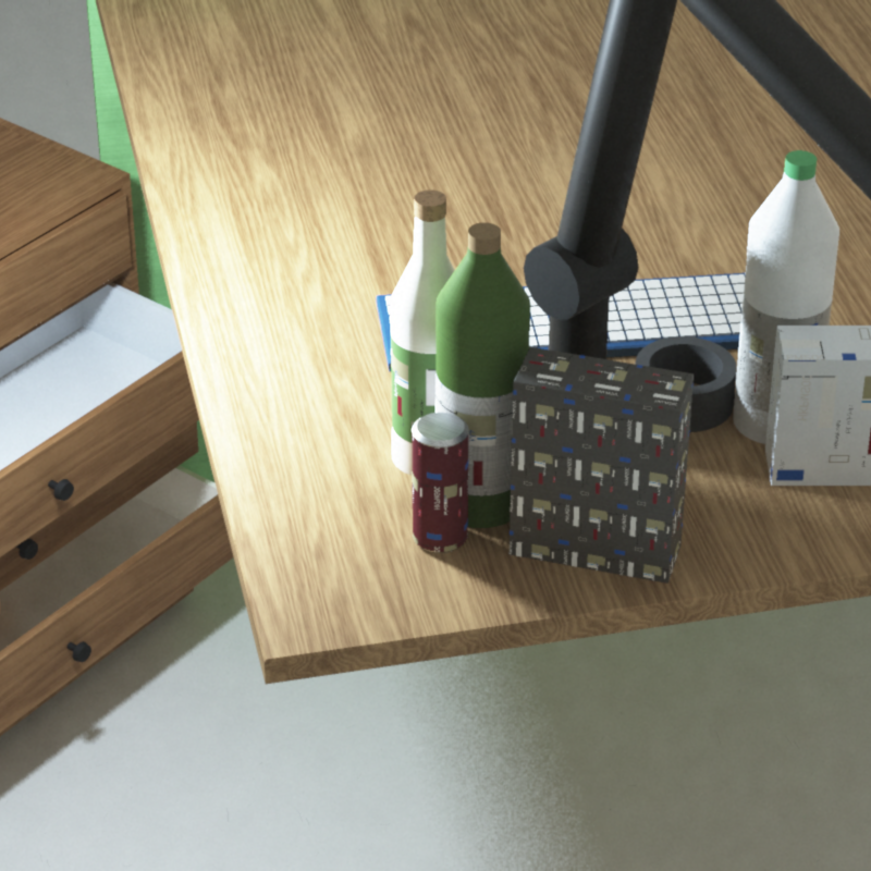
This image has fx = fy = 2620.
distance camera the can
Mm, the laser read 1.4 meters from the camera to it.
Depth: 1.4 meters.
